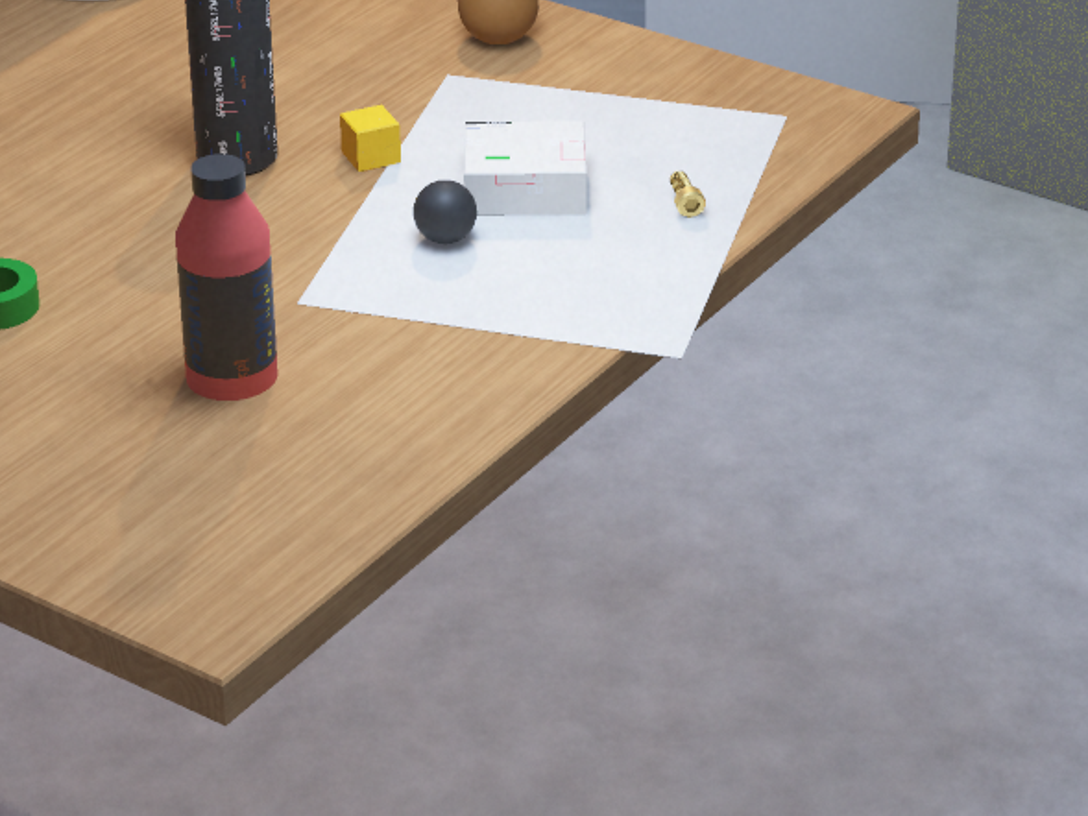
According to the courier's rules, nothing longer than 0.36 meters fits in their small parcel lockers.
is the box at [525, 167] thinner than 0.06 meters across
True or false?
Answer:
False.
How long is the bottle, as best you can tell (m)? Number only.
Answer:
0.14
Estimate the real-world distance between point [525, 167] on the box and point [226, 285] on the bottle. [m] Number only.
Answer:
0.28
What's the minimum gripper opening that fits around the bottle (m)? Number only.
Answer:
0.05
